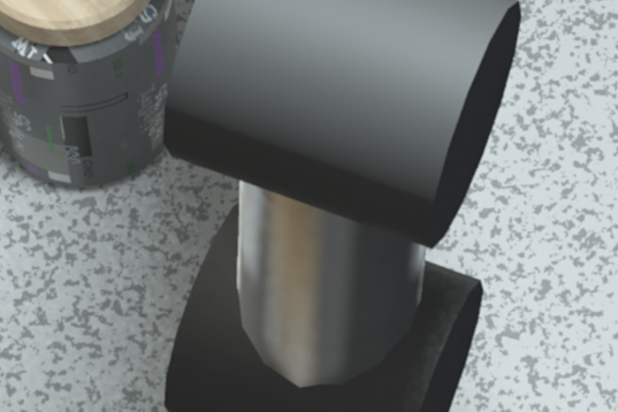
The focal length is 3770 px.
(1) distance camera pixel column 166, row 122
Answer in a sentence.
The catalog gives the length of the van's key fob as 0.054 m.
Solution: The distance from the camera to pixel column 166, row 122 is 0.95 m.
